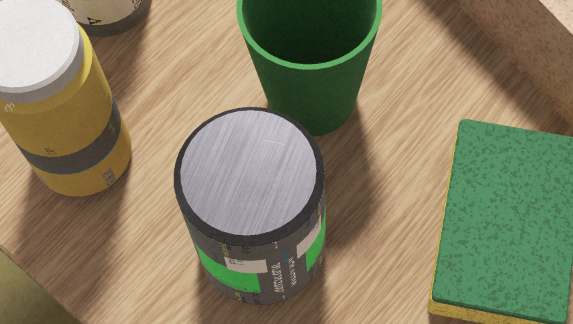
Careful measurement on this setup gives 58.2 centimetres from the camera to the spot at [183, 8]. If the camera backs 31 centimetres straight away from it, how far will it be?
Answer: 89.2 centimetres.
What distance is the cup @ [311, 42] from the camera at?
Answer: Approximately 54.5 centimetres.
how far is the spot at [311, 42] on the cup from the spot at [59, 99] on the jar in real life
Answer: Approximately 16.2 centimetres.
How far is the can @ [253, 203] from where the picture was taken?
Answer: Approximately 42.2 centimetres.
